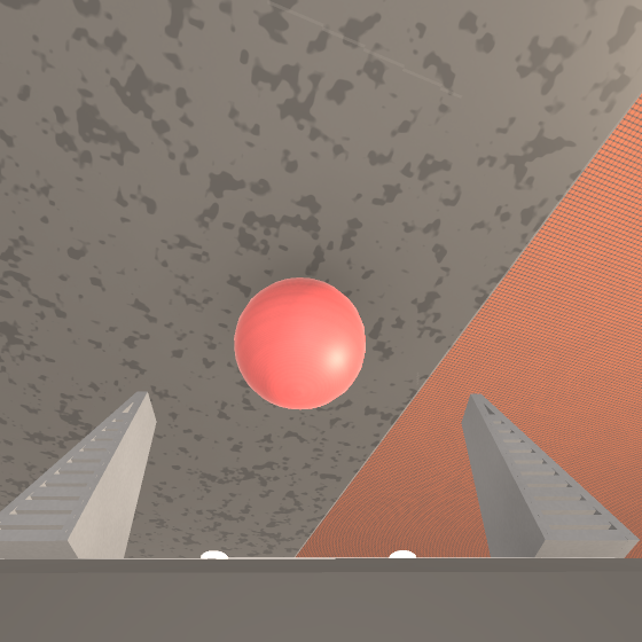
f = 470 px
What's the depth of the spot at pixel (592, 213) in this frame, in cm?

89.3

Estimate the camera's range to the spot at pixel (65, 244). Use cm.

16.4

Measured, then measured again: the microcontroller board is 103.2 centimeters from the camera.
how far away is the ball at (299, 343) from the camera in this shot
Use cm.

14

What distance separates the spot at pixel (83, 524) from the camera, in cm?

9.7

